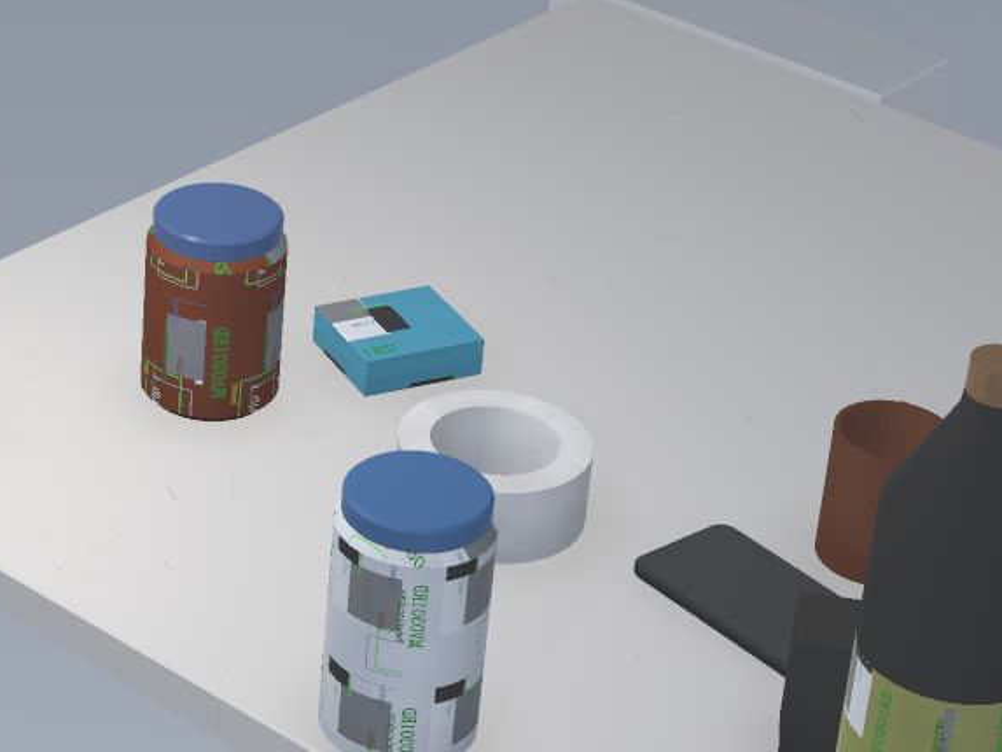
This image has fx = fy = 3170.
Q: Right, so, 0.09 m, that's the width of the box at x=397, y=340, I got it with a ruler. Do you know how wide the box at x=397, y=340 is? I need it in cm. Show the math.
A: Physical size ≈ 9.0 cm, as given
Answer: 9.0 cm
